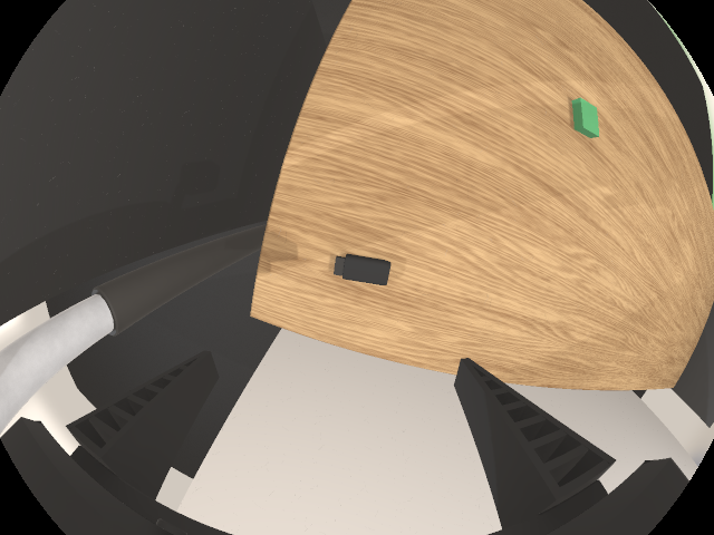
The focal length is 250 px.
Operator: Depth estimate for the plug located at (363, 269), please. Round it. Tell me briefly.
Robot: 22 centimeters or so.
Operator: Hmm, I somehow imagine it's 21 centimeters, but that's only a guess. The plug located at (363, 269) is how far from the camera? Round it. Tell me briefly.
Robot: 22 centimeters, roughly.
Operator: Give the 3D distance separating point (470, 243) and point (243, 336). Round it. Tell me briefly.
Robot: Around 132 centimeters.
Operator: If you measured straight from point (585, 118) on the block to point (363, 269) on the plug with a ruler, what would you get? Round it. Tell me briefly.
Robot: ~30 centimeters
